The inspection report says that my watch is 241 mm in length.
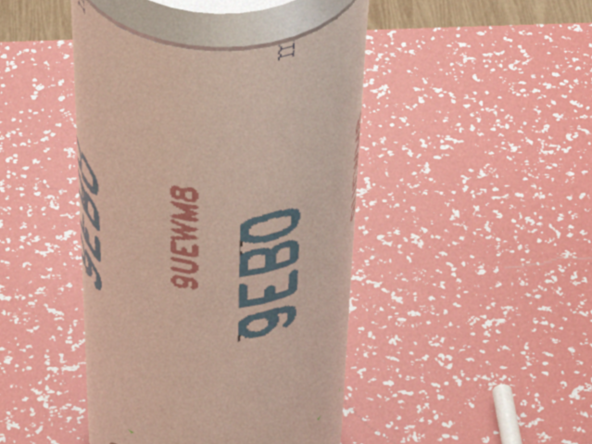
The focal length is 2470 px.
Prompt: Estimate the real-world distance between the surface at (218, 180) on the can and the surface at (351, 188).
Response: 35 mm

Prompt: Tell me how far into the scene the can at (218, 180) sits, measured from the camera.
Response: 436 mm

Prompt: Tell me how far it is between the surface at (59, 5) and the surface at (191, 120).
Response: 1725 mm

